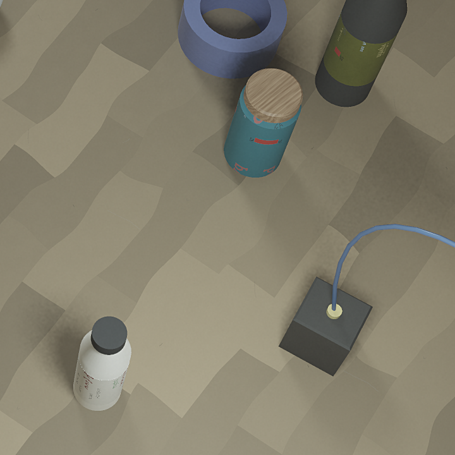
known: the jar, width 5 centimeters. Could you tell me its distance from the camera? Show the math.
Real size = 5.0 cm (given)
Endpoints: (234, 113), (292, 132)
Size in the image = sqrt((292 - 234)^2 + (132 - 113)^2) = 61 px
Focal length ≈ 1290 px
Depth = focal length * real size / size in the image = 1290 * 5.0 / 61 = 105.7 cm
